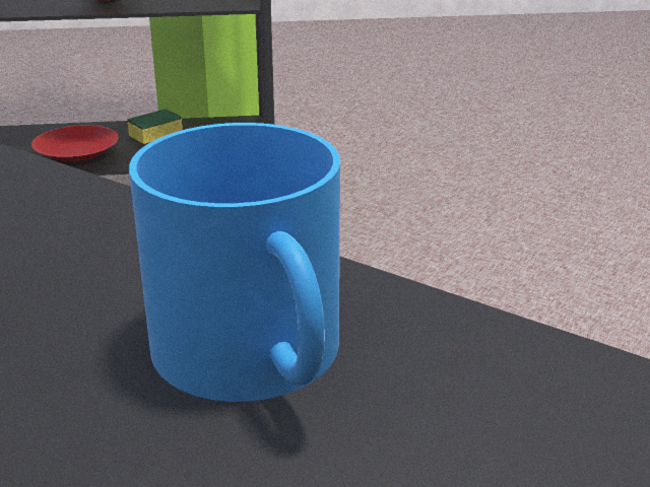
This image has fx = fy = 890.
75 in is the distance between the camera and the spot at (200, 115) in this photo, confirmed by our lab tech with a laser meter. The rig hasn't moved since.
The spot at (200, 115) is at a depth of 75 in.
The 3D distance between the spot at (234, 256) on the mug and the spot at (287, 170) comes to 3.2 in.
